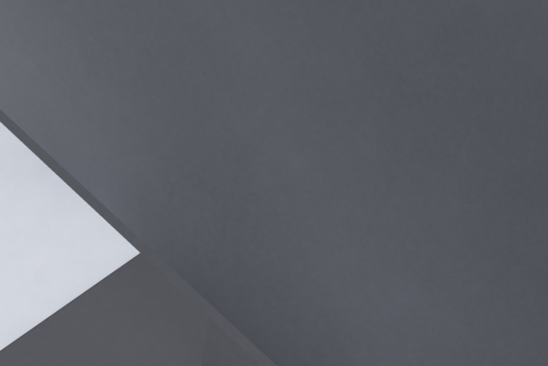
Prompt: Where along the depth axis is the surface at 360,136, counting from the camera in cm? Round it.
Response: Its depth is about 26 cm.

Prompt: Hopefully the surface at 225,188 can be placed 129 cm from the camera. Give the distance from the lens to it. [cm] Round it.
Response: The camera is 32 cm from the surface at 225,188.

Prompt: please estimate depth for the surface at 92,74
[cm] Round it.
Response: Somewhere near 35 cm.

